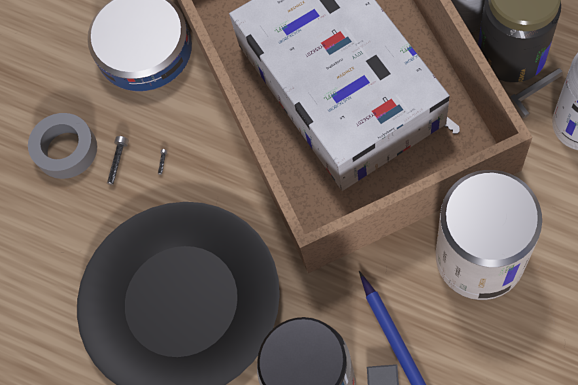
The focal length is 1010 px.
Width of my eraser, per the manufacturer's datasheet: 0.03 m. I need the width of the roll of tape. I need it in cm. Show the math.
Depth ≈ 84.8 cm
Endpoints: (39, 122), (86, 169)
Apparent size = √((86 - 39)² + (169 - 122)²) = 66 px
Physical size = depth × apparent size / focal length = 84.8 × 66 / 1010 = 5.5 cm
